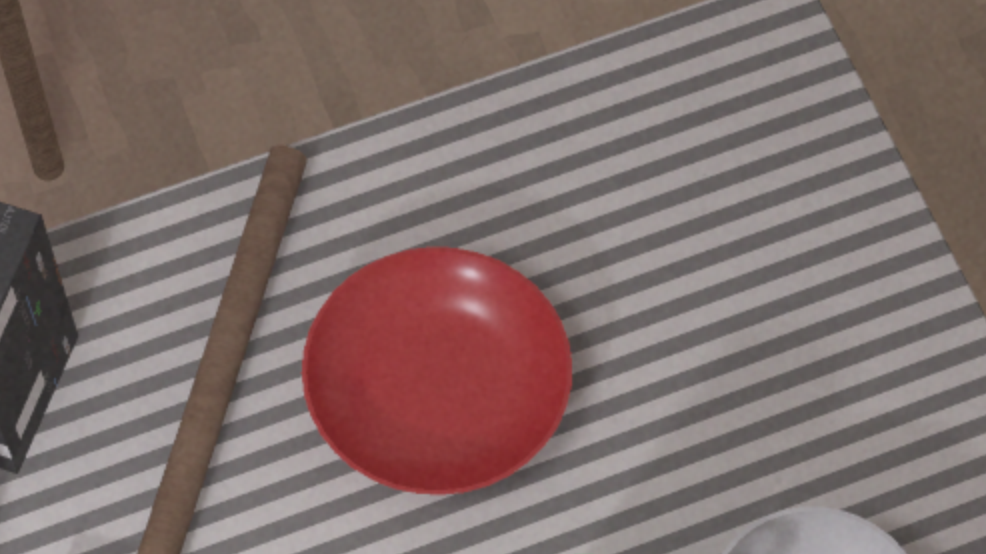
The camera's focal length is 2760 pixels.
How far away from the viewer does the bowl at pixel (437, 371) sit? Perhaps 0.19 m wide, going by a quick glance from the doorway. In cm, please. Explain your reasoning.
Physical size ~ 16.1 cm
Edge pixels: (303, 371), (571, 371)
Size in pixels = 571 - 303 = 268 px
Depth = focal length * physical size / size in pixels = 2760 * 16.1 / 268 = 165.8 cm
